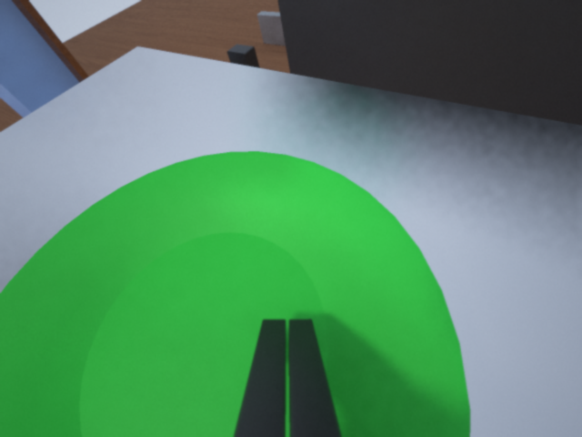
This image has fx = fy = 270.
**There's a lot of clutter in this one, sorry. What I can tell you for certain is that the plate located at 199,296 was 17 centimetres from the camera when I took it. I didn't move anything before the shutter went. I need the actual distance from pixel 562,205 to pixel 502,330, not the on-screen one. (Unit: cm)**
9.6 centimetres.

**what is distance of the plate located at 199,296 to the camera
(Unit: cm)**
17 centimetres.

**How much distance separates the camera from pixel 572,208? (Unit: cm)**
16.7 centimetres.

